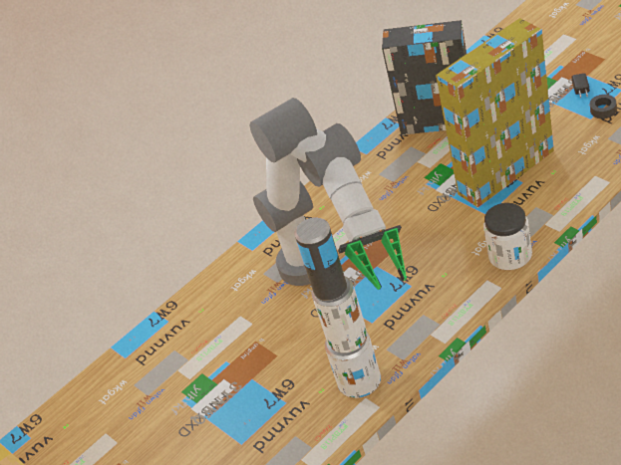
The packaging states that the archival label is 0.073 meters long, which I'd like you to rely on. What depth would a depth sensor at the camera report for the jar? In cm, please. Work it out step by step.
True size ≈ 11.8 cm
Edge pixels: (502, 203), (513, 269)
Apparent size = sqrt((513 - 502)^2 + (269 - 203)^2) = 67 px
Focal length ≈ 1220 px
Depth = focal length * true size / apparent size = 1220 * 11.8 / 67 = 214.9 cm
